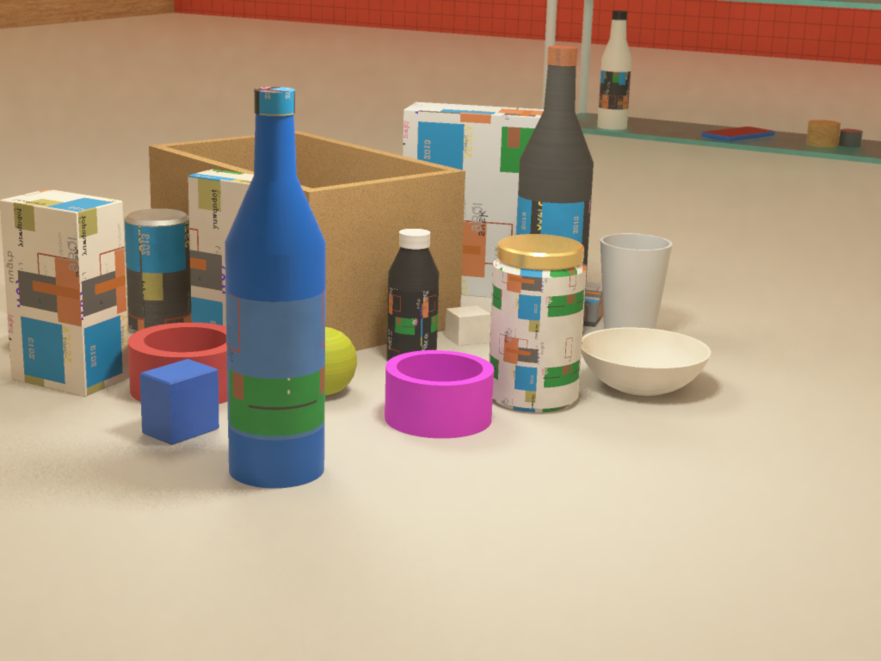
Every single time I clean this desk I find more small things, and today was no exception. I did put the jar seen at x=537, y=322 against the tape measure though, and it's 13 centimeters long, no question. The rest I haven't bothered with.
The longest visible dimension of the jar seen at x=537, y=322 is 13 centimeters.
